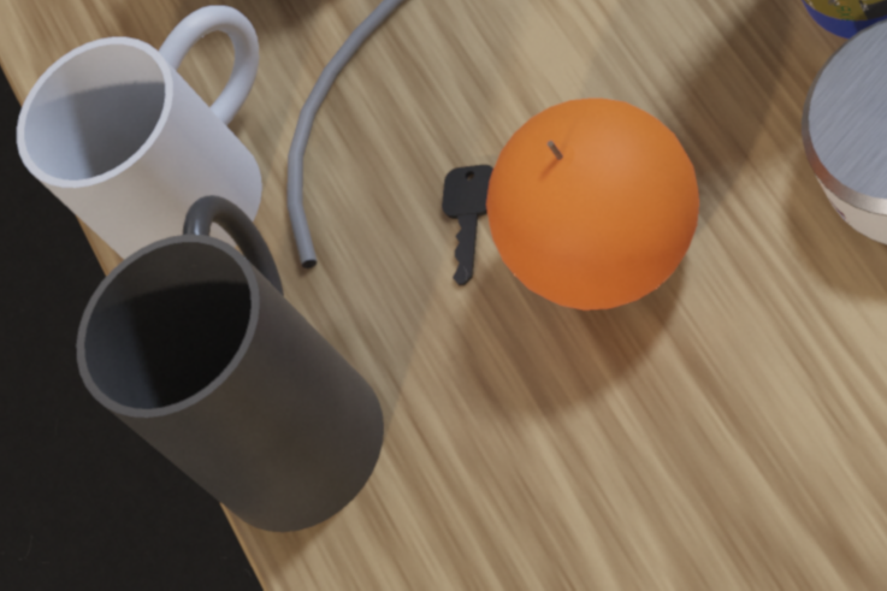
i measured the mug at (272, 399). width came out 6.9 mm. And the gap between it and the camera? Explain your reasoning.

6.9 mm can't be right, so I'll go by the picture.
True size ≈ 6.9 cm
Opposite edges: (156, 447), (308, 322)
Size in pixels = √((308 − 156)² + (447 − 322)²) = 197 px
Focal length ≈ 2640 px
Distance from the camera = focal length × true size / size in pixels = 2640 × 6.9 / 197 = 92.5 cm
